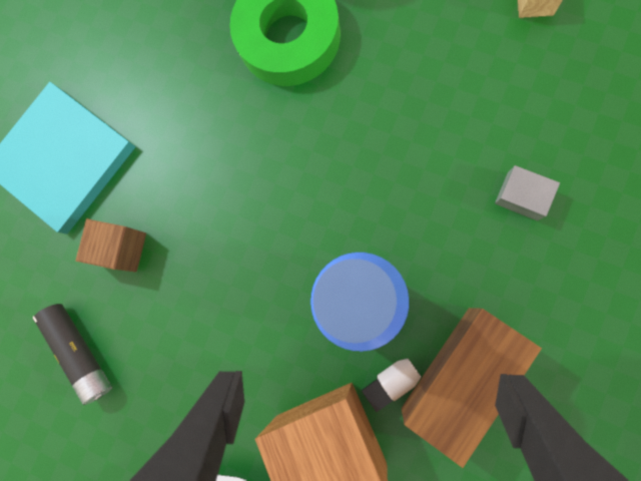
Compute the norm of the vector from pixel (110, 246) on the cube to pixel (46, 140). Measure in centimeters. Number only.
9.9
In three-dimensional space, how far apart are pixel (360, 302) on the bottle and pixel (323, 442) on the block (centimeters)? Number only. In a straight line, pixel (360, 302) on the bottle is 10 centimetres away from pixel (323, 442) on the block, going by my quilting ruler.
10
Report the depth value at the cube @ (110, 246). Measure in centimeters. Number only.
27.4
